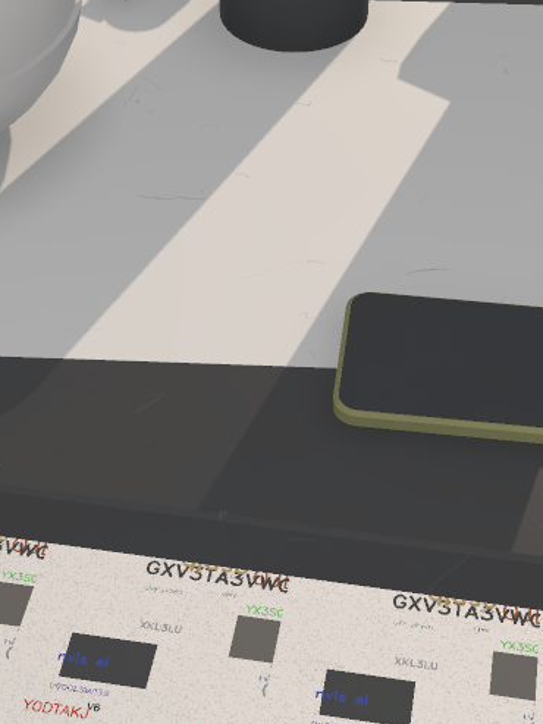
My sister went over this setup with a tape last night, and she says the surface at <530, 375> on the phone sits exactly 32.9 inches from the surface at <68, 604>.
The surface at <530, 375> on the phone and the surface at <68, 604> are 32.9 inches apart.
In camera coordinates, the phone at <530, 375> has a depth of 20.4 inches.
